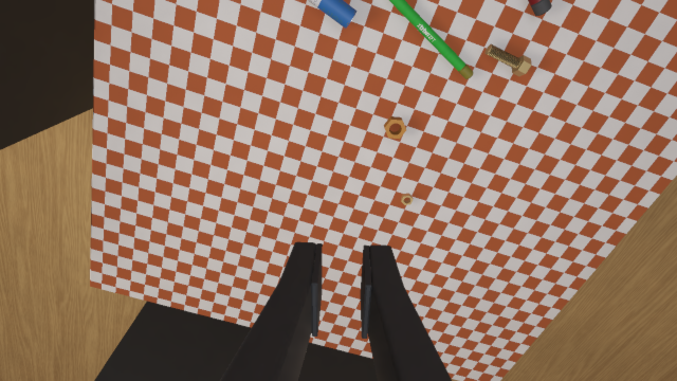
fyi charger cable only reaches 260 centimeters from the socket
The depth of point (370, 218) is 36 centimeters.
